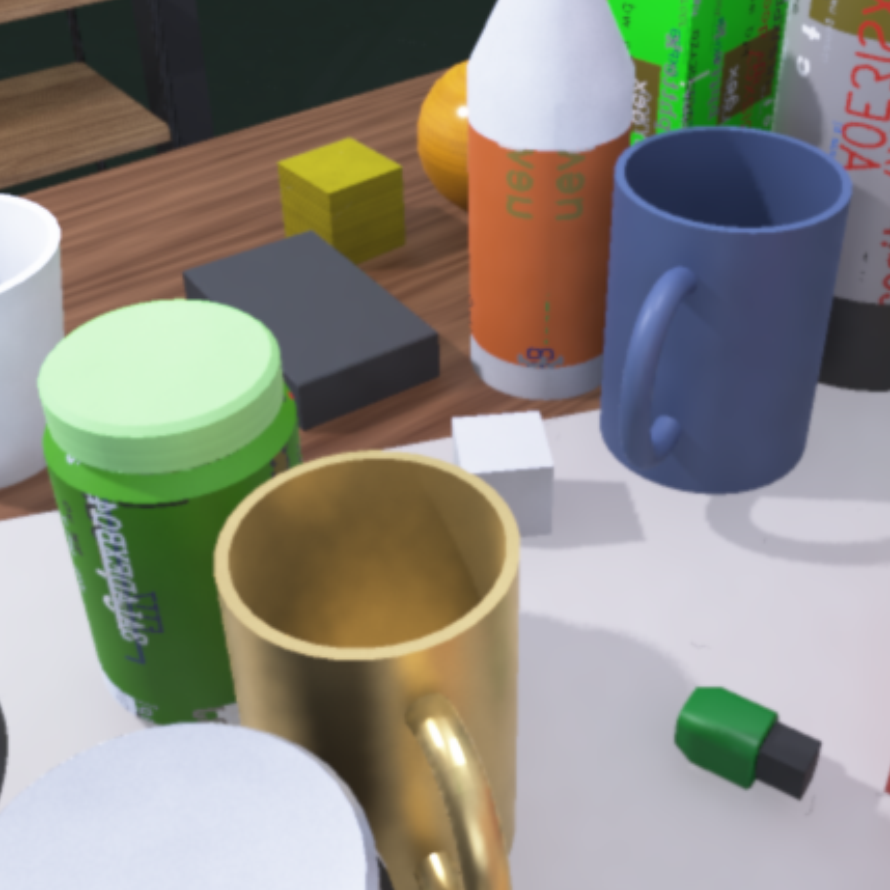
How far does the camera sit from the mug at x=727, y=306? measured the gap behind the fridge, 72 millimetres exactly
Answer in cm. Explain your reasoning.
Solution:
Real size: about 7.3 cm
Endpoints: (606, 302), (829, 317)
Size in the image = sqrt((829 - 606)^2 + (317 - 302)^2) = 224 px
Focal length: about 1290 px
Distance from the camera = focal length * real size / size in the image = 1290 * 7.3 / 224 = 42.0 cm
